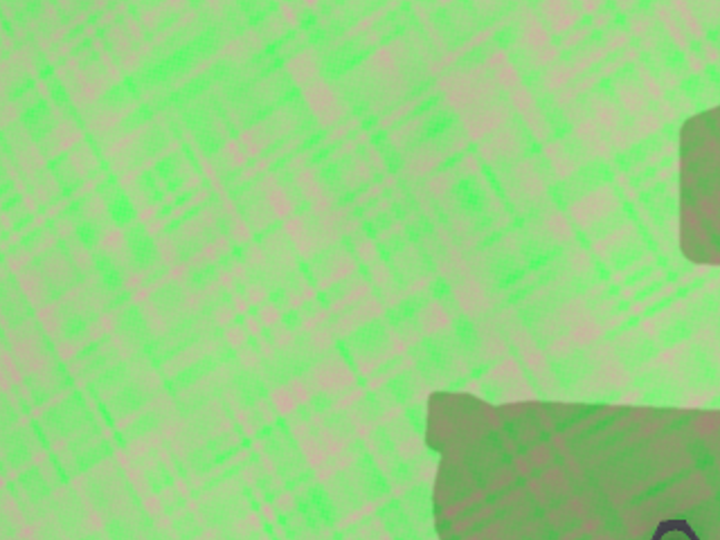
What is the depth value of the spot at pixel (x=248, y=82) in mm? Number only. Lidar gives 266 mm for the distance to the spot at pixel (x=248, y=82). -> 266
